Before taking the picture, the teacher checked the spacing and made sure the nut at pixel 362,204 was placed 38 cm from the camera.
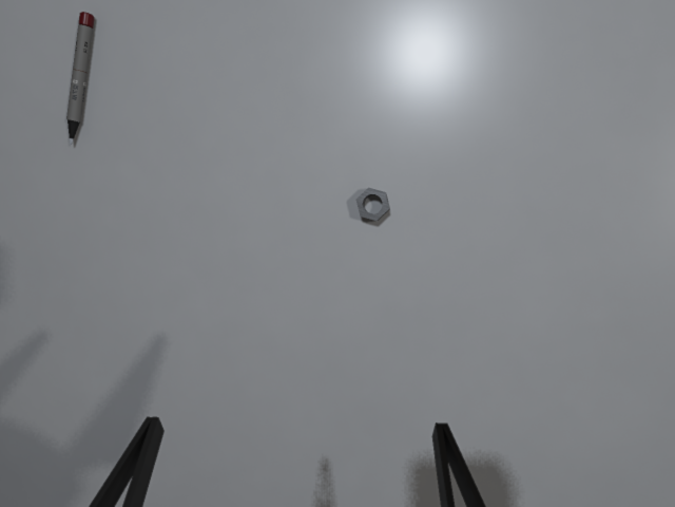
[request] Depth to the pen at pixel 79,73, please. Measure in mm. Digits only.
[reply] 418
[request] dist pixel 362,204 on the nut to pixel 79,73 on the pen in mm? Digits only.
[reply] 258
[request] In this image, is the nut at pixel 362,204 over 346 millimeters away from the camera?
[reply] yes
